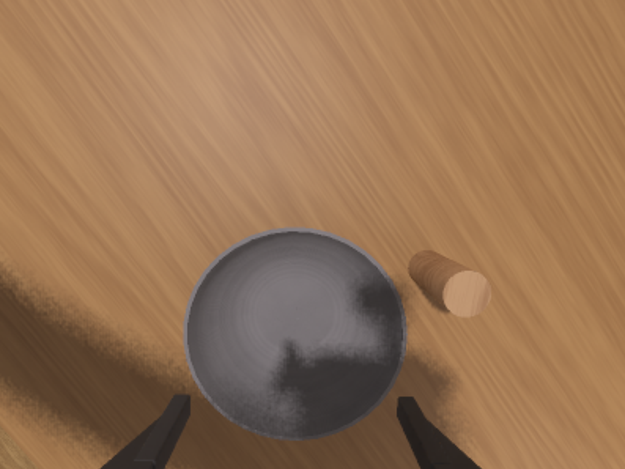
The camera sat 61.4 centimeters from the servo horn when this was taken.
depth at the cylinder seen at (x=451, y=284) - 23.2 centimeters
